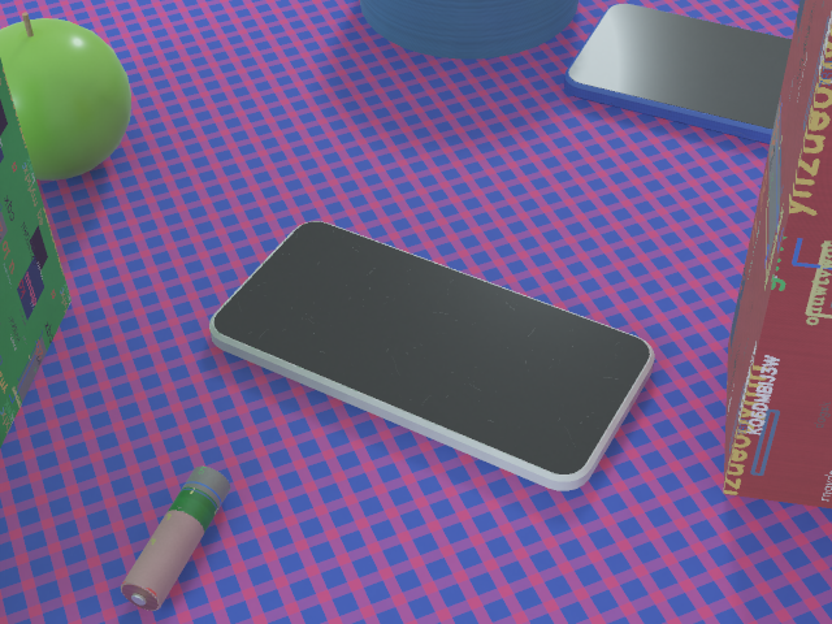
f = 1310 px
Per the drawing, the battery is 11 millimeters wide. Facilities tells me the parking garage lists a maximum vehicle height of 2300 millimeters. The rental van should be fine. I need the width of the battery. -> For the battery, the width is 11 millimeters.
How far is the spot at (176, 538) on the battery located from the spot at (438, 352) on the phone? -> The vector from the spot at (176, 538) on the battery to the spot at (438, 352) on the phone has a length of 96 millimeters.
